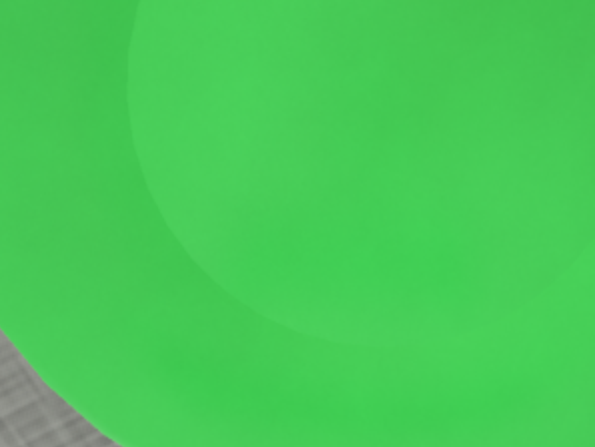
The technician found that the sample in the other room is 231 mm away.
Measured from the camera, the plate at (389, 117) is 201 mm away.
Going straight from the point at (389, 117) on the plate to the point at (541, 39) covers 43 mm.
